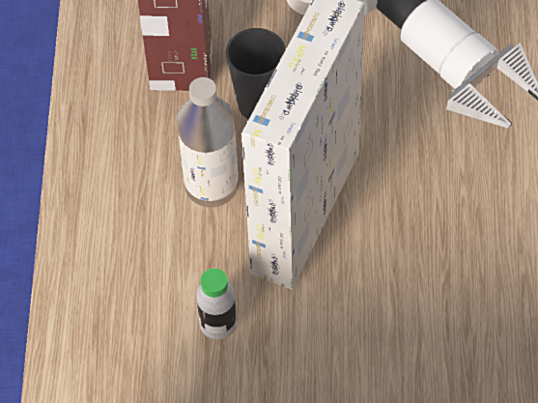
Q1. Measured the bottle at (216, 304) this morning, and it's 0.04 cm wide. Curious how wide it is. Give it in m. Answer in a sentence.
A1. That 0.04 cm doesn't fit this picture. I'd estimate 0.04 metres.

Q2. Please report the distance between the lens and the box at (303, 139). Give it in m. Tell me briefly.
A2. 1.87 metres, roughly.

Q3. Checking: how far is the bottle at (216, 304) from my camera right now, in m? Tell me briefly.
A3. 1.98 metres from the camera.

